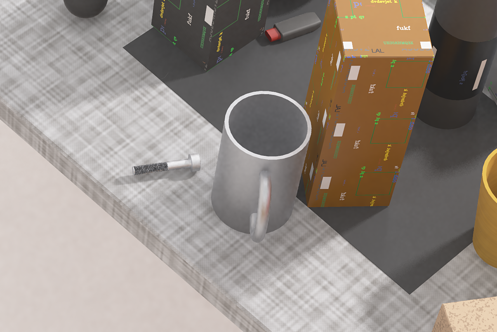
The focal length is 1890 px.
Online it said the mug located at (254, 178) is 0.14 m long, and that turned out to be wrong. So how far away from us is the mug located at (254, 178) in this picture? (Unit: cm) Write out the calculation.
Physical span ~ 12.1 cm
Opposite edges: (242, 232), (275, 92)
Span in the image = sqrt((275 - 242)**2 + (232 - 92)**2) = 144 px
Depth = focal length * physical span / span in the image = 1890 * 12.1 / 144 = 158.8 cm
